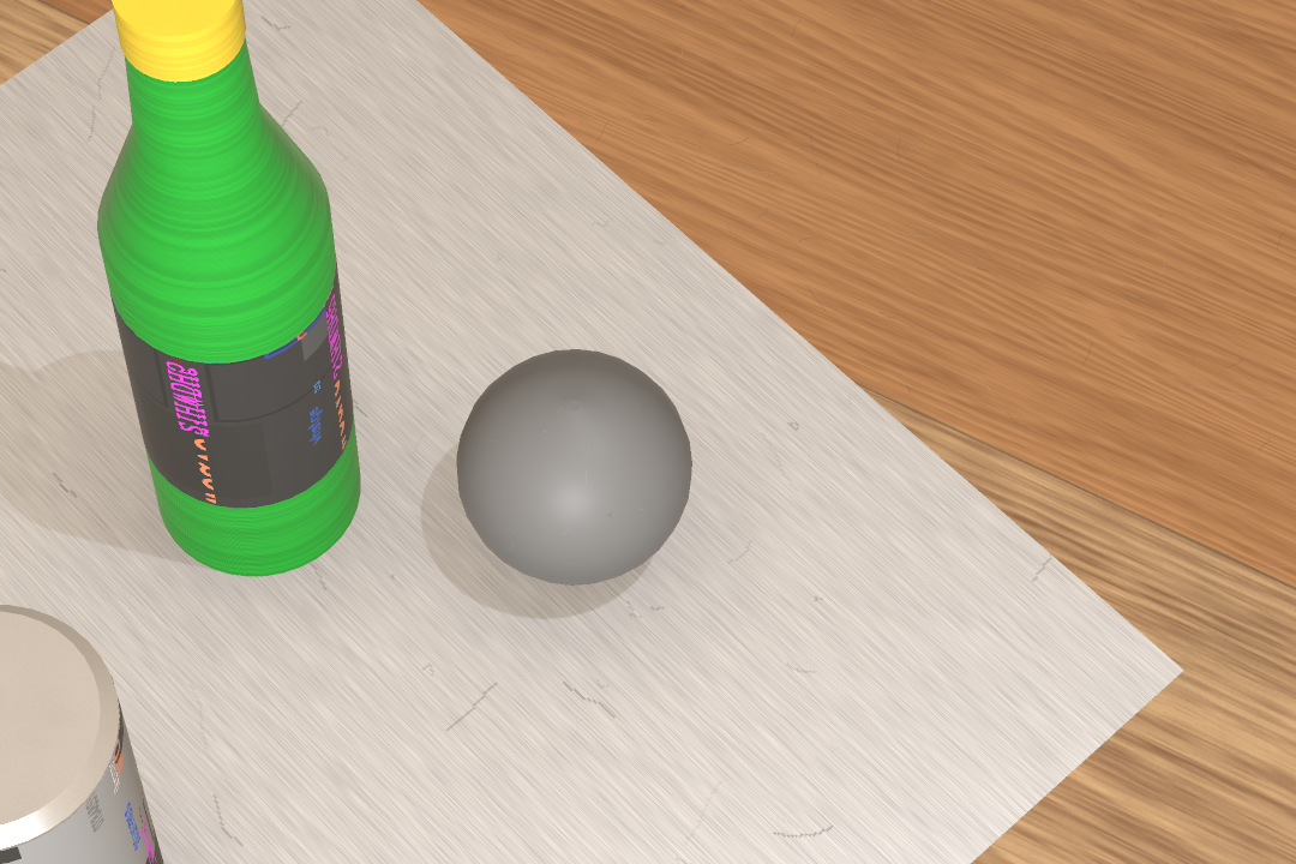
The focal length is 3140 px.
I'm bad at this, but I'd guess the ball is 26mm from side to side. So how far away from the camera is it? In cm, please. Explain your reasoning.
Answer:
True span ≈ 6.5 cm
Endpoints: (469, 418), (681, 516)
Span in the image = sqrt((681 - 469)^2 + (516 - 418)^2) = 234 px
Depth = focal length * true span / span in the image = 3140 * 6.5 / 234 = 87.2 cm
